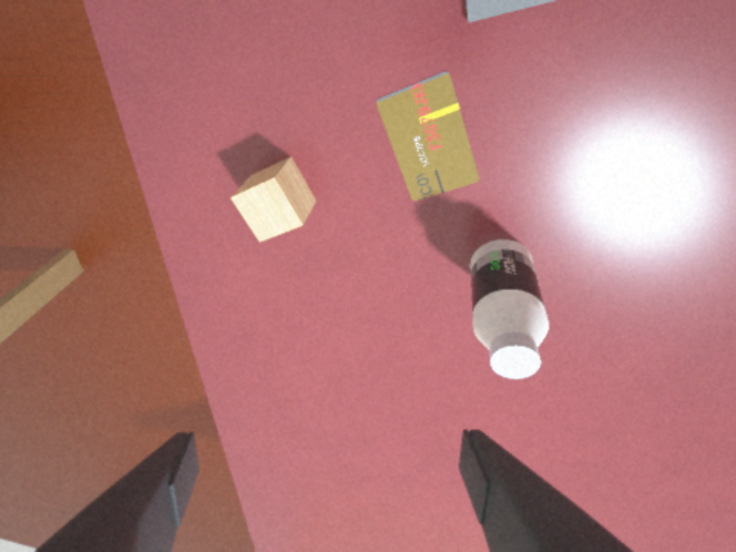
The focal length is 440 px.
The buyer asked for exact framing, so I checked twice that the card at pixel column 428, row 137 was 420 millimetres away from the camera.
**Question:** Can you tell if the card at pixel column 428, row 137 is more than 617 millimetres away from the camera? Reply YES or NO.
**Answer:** NO

